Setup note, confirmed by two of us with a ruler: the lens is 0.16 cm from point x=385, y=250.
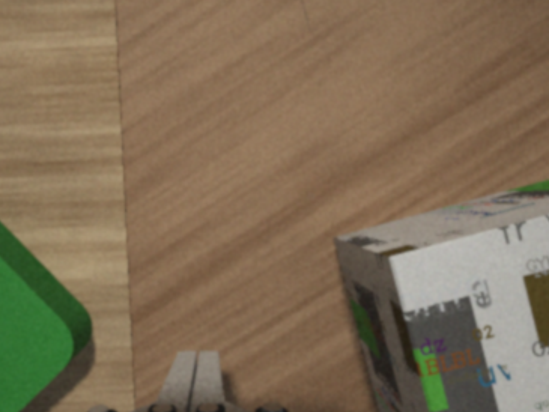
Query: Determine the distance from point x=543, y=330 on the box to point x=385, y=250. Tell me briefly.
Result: It comes to 5.1 cm.
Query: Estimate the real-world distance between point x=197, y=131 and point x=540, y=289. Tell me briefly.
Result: roughly 14.3 cm
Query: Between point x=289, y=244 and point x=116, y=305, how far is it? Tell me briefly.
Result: About 8.8 cm apart.
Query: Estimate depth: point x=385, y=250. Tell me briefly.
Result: That 0.16 cm doesn't fit this picture. I'd estimate 14.2 cm.
